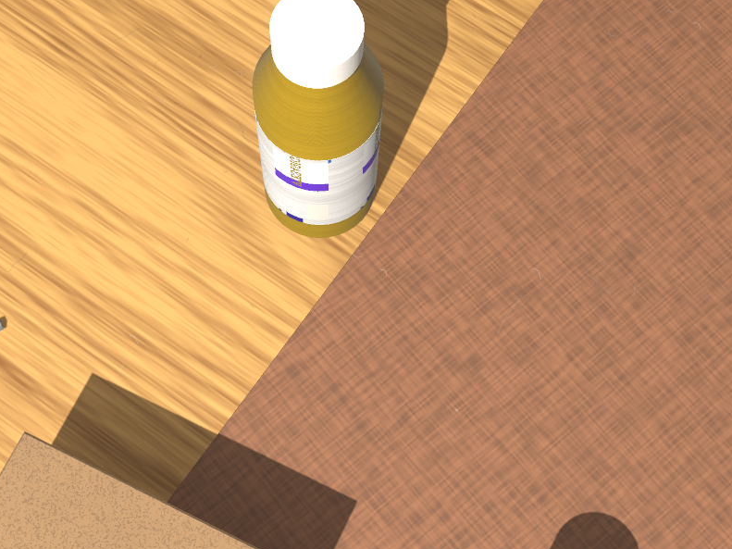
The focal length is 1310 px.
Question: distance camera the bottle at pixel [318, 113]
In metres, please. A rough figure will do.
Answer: Looks like 0.43 m.

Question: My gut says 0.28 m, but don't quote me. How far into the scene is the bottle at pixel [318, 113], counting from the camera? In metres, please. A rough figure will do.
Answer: Close to 0.43 m.

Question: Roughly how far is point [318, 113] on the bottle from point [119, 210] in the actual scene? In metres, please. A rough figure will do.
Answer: Estimated: 0.13 m.

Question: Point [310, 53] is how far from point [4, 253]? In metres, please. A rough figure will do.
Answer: Straight line: 0.18 m.

